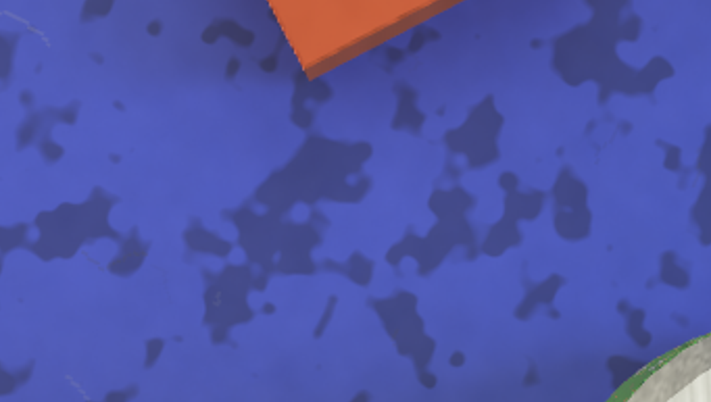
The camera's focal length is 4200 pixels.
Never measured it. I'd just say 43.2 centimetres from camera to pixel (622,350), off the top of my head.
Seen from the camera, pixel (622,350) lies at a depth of 68 centimetres.
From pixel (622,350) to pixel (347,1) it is 7.4 centimetres.
